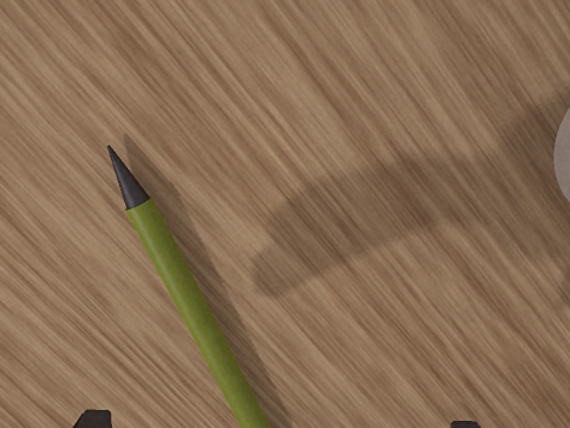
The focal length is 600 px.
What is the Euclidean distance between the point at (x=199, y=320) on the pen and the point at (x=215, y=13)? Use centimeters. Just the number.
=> 10.1
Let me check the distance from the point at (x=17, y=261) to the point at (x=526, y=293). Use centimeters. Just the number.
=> 18.2
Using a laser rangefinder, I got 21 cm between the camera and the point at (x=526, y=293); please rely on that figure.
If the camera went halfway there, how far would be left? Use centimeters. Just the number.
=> 10.5
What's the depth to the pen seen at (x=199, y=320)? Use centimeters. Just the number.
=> 19.8
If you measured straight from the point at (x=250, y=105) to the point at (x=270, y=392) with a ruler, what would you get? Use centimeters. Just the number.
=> 10.4
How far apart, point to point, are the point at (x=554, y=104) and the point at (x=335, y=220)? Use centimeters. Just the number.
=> 7.6
